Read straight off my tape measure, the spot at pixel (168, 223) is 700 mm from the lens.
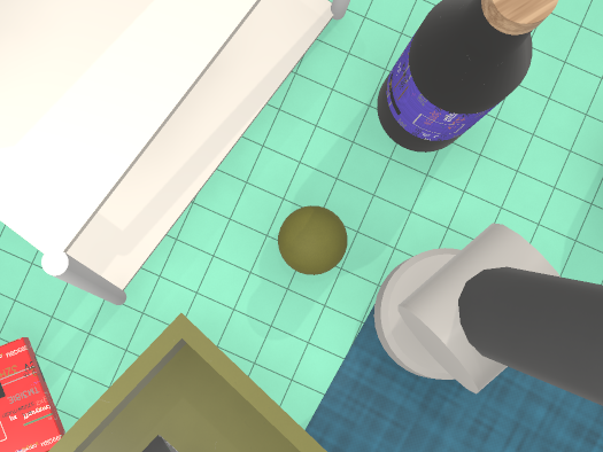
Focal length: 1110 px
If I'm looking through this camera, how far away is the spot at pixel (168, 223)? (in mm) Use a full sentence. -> The z-distance from the camera to the spot at pixel (168, 223) is 700 mm.
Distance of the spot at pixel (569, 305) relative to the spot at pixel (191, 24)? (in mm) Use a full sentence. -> Measured in 3D, the distance from the spot at pixel (191, 24) to the spot at pixel (569, 305) is 187 mm.
